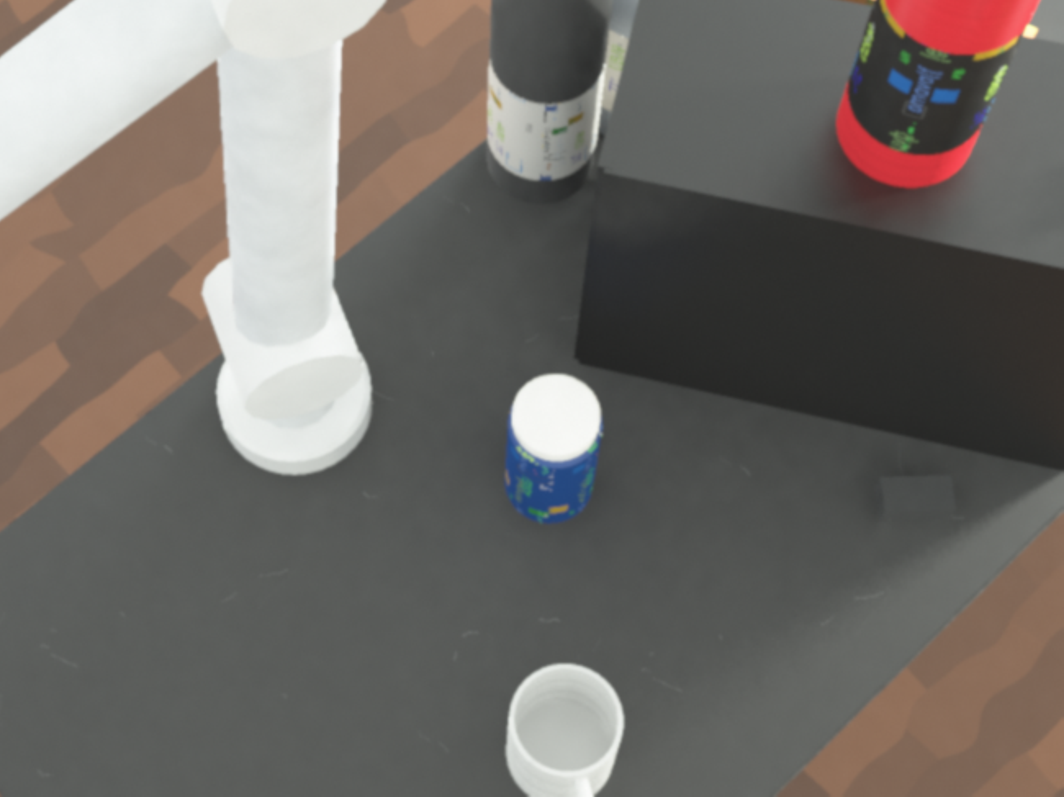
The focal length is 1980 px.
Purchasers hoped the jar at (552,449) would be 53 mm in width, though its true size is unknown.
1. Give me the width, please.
The width across the jar at (552,449) works out to 63 mm.
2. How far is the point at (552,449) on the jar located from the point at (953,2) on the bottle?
Going straight from the point at (552,449) on the jar to the point at (953,2) on the bottle covers 436 mm.
